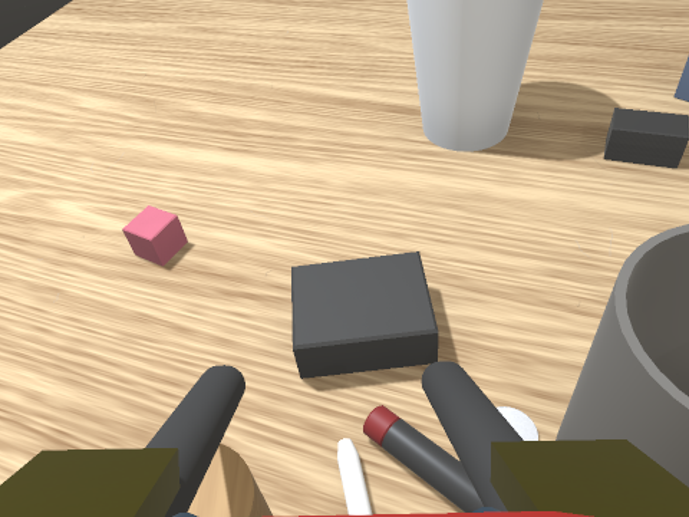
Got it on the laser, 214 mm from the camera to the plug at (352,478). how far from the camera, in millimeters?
214
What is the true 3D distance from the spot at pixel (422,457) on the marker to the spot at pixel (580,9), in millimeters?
419
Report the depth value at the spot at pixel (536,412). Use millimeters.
235
